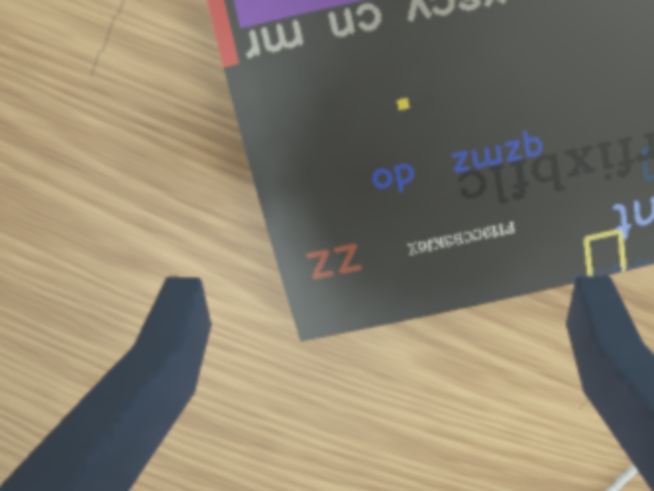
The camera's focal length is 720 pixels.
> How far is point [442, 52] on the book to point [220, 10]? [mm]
Somewhere around 51 mm.
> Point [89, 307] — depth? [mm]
Roughly 199 mm from the viewpoint.
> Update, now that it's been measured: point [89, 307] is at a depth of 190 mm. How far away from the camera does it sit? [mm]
The camera is 190 mm from point [89, 307].
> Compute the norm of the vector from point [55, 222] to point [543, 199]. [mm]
It comes to 123 mm.
